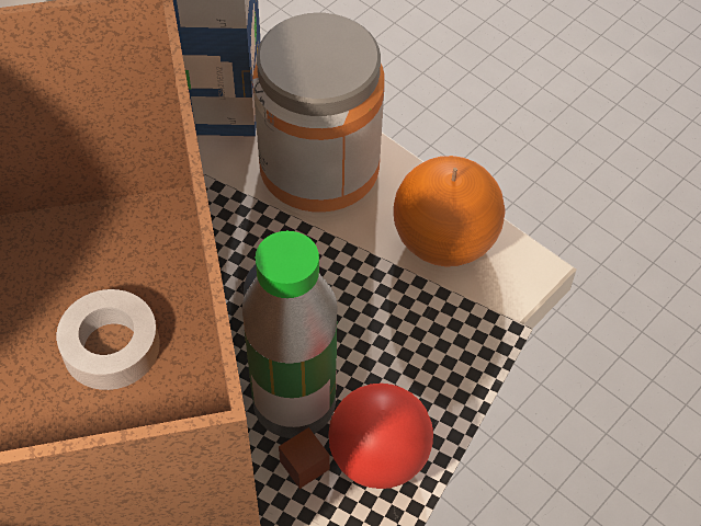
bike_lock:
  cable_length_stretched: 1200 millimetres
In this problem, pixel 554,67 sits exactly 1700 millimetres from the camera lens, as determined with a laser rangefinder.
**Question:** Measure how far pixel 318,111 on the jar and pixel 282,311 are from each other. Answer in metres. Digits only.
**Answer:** 0.129

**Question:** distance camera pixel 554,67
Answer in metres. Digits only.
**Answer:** 1.7

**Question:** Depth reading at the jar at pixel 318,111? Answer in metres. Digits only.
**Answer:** 0.55

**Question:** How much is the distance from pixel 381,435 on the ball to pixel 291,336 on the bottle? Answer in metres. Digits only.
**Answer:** 0.065

